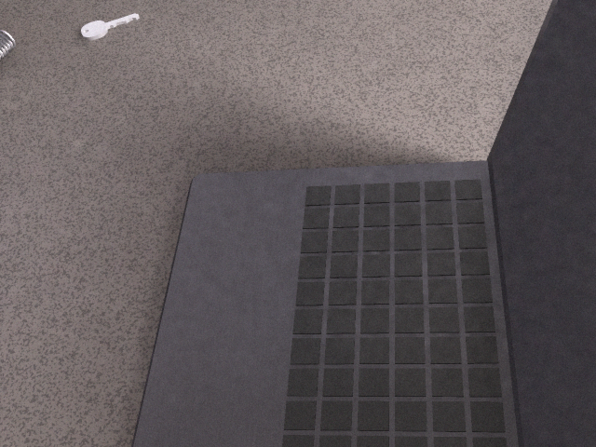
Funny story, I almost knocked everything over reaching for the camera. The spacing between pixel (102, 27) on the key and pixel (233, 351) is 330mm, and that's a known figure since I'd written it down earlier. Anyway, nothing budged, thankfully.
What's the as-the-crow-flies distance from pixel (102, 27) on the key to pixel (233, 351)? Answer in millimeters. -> 330mm.
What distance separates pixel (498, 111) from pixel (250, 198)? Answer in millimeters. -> 167mm.
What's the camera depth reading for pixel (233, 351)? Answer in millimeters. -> 385mm.
